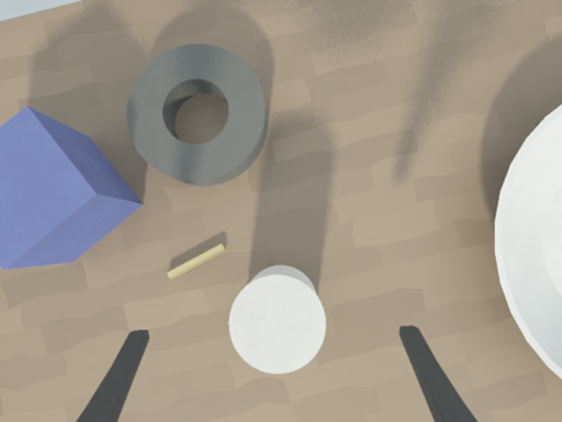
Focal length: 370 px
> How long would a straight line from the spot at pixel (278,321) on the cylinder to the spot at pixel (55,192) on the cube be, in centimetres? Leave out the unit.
10.2
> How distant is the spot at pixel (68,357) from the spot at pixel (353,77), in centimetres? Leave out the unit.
20.7
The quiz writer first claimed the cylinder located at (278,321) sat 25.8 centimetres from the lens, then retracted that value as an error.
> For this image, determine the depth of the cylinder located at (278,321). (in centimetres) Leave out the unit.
14
